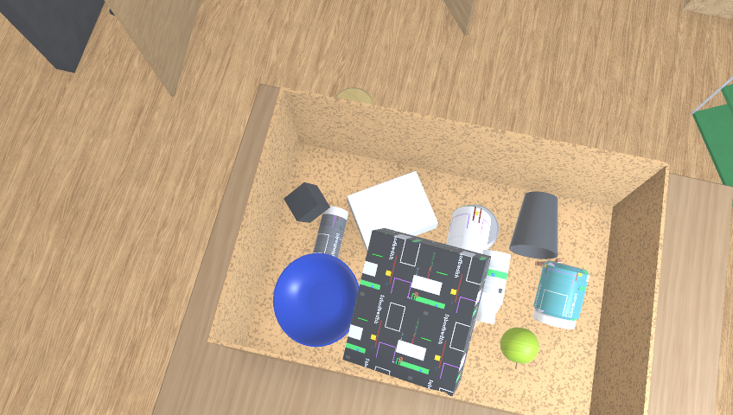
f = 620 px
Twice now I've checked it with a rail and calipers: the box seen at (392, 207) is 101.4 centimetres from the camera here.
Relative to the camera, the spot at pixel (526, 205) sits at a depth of 99.4 centimetres.
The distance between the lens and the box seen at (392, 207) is 101.4 centimetres.
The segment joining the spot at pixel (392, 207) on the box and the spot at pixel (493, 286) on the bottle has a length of 22.7 centimetres.
